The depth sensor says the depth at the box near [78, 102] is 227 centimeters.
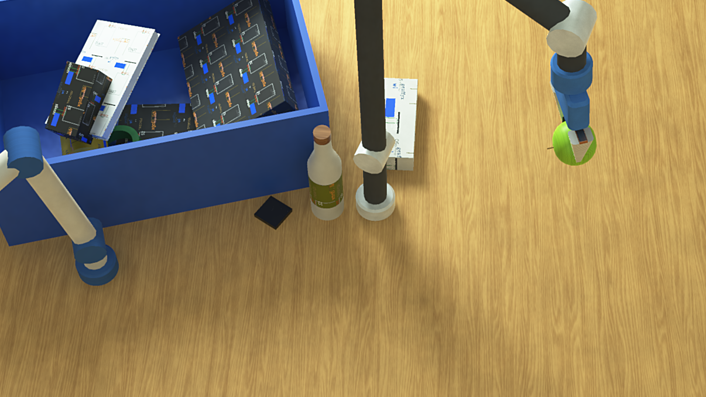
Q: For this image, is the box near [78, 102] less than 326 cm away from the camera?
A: Yep.
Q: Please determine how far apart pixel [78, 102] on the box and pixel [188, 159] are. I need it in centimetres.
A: 22
